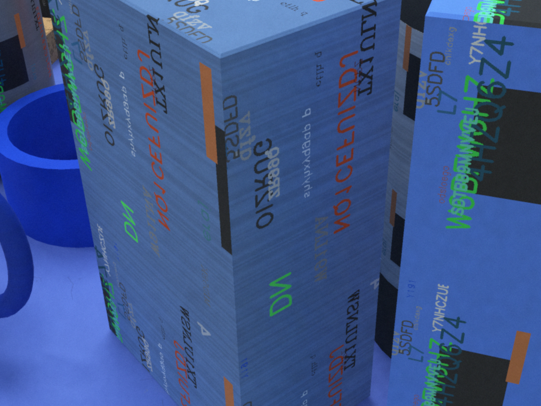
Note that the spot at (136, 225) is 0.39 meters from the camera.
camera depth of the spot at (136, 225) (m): 0.39
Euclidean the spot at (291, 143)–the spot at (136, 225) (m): 0.112
